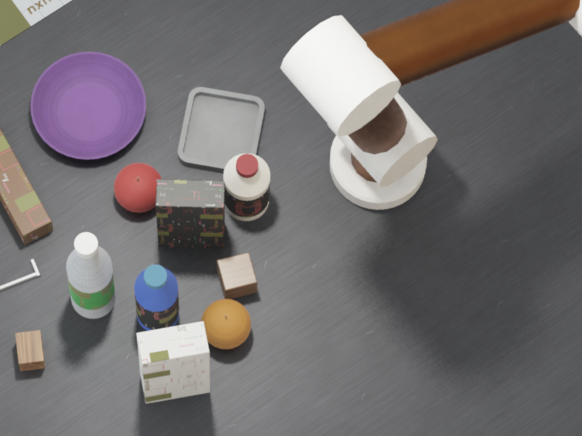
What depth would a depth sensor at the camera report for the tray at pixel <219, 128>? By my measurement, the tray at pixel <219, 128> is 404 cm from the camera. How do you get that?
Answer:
Depth ~ 404.0 cm (given)
So the depth is 404.0 cm.
